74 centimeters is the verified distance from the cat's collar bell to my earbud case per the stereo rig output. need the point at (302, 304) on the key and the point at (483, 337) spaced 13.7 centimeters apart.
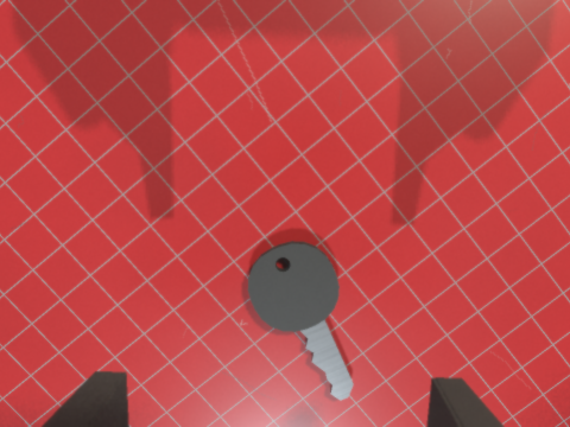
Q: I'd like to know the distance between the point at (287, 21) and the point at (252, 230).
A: 5.5 centimeters
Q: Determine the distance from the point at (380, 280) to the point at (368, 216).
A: 1.8 centimeters
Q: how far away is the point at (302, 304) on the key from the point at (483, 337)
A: 5.3 centimeters
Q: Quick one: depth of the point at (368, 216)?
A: 12.7 centimeters
